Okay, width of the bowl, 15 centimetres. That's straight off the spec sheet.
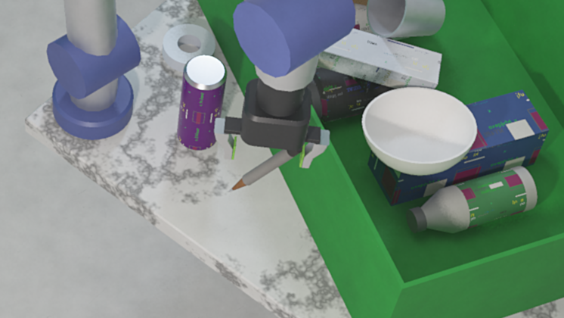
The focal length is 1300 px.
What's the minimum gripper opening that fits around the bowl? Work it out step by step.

Physical span ≈ 15.0 cm (your figure)
No estimate is needed, so the answer is 15.0 cm.
